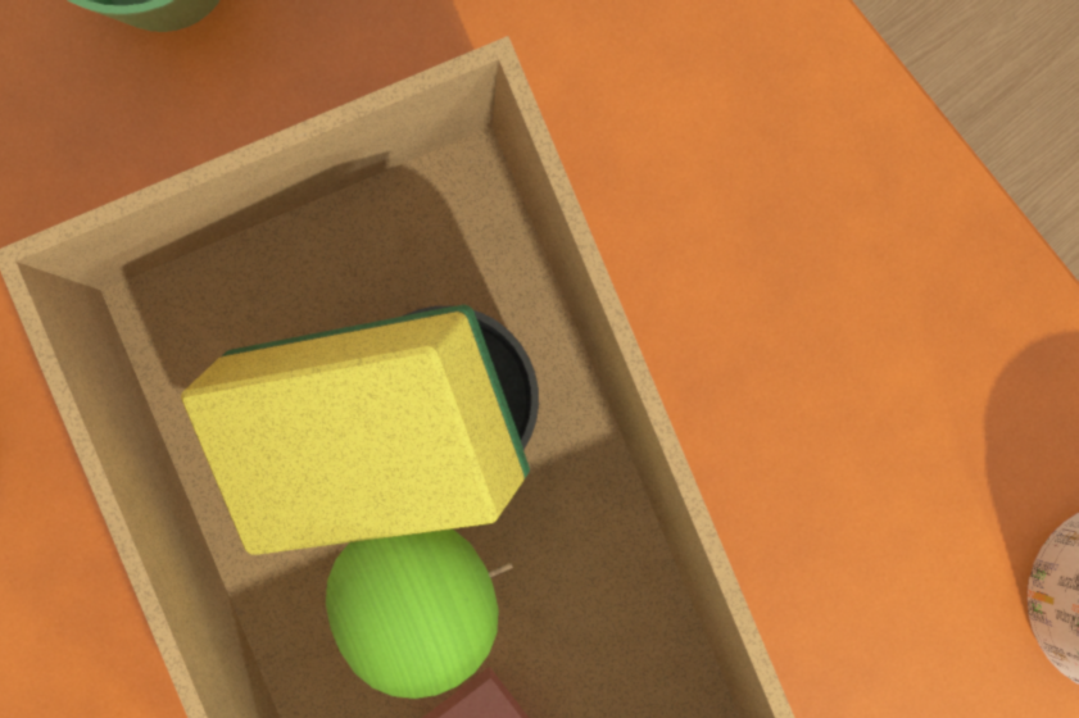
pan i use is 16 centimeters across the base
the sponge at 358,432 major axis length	11.9 centimeters
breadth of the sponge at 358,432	8.1 centimeters
